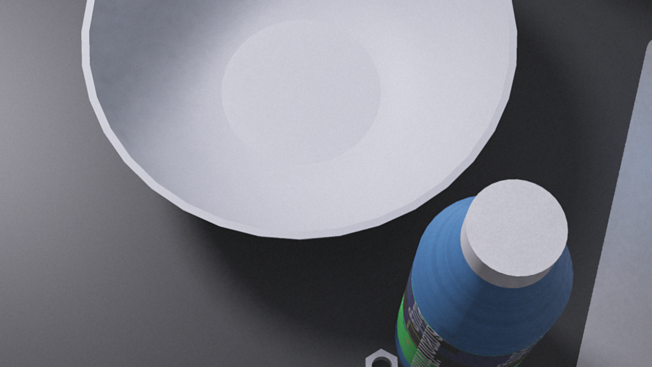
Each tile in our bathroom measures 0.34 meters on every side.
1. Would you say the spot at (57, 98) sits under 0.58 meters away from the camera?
Yes
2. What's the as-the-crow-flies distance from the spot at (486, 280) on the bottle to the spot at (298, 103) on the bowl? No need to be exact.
They're about 0.18 meters apart.
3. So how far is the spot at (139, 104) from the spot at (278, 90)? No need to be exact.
Straight line: 0.06 meters.
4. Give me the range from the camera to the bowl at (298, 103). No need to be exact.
That's 0.49 meters.
